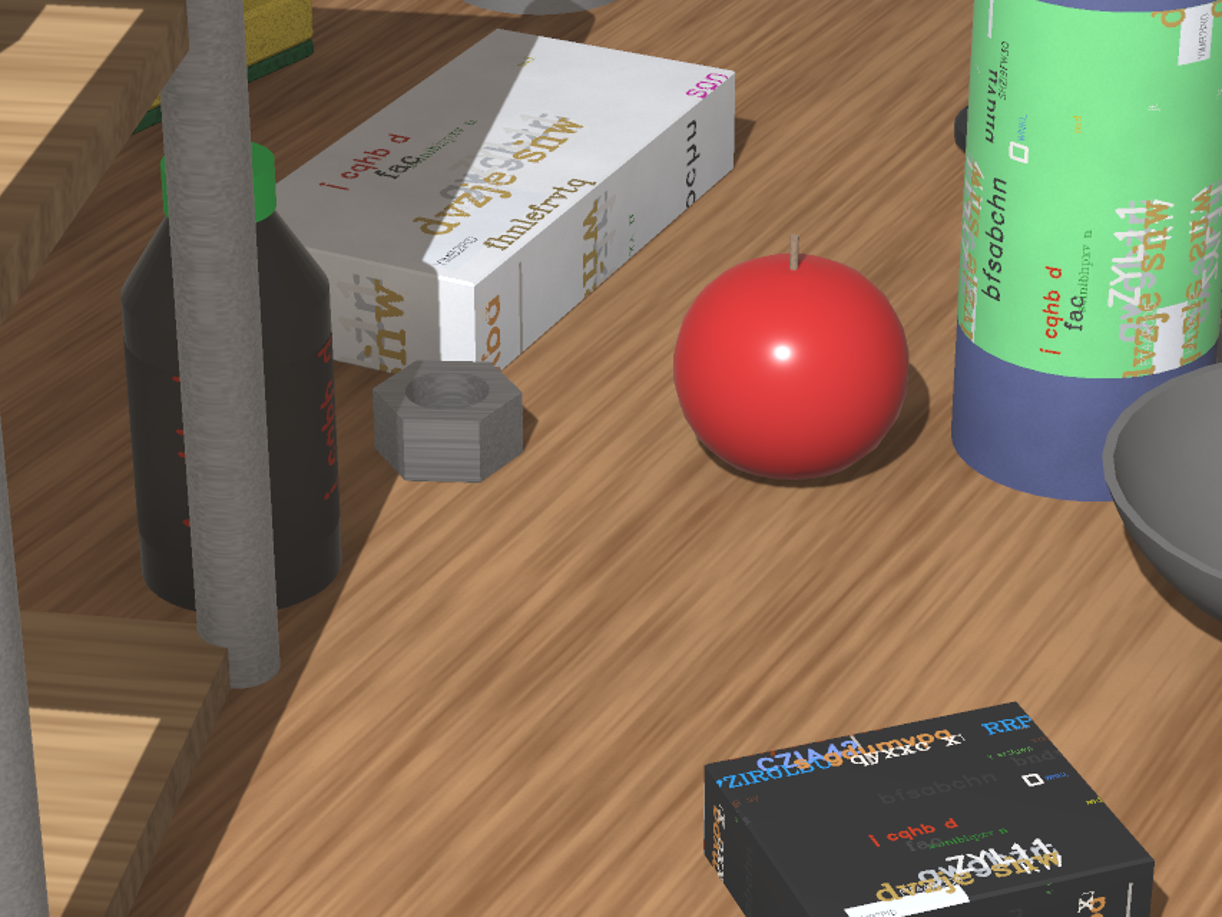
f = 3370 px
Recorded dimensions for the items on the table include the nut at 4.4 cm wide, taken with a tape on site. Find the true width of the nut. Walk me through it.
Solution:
True size ≈ 4.4 cm (given)
Answer: 4.4 cm
